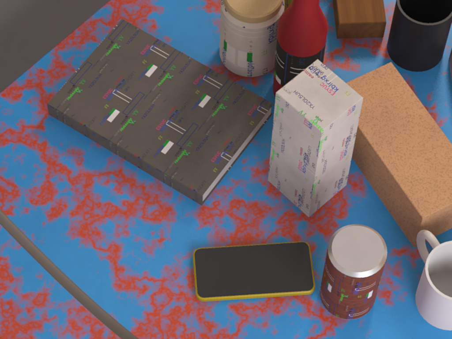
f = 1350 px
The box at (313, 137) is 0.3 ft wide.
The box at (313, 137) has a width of 0.3 ft.
